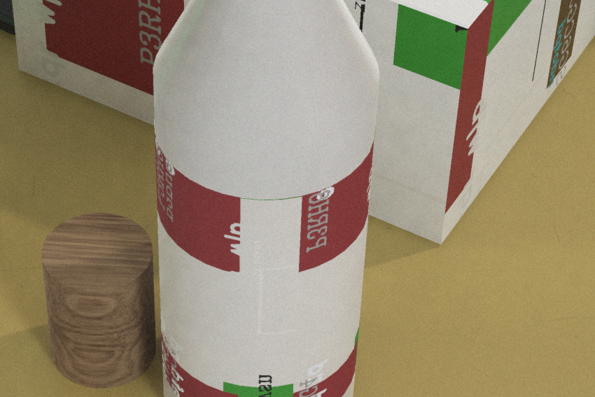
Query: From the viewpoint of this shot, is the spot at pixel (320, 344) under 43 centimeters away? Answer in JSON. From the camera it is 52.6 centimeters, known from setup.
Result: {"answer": false}
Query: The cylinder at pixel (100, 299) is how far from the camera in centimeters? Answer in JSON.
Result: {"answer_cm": 54.5}
